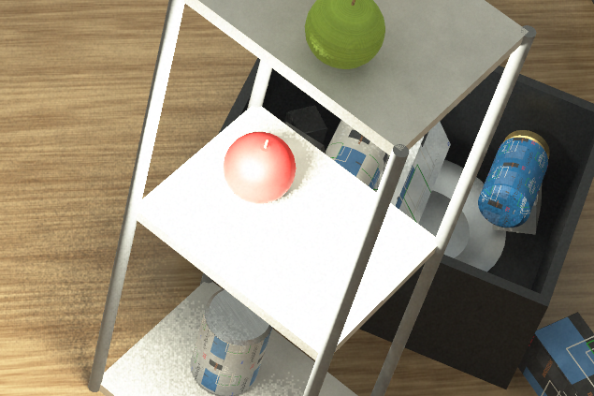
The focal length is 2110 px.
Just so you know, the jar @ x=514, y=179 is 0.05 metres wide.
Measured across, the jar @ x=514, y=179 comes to 0.05 metres.
